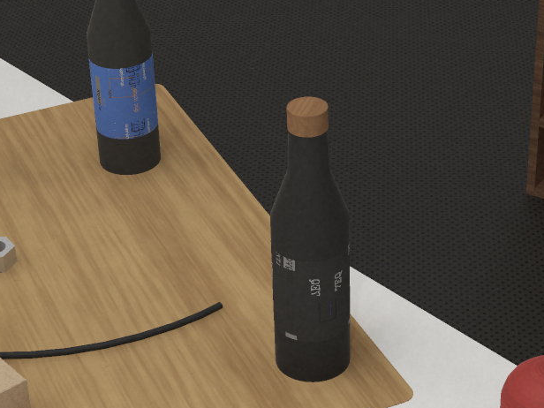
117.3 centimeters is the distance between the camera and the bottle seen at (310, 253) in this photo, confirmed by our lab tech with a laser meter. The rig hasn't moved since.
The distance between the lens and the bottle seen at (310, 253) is 117.3 centimeters.
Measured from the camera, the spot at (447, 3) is 390.5 centimeters away.
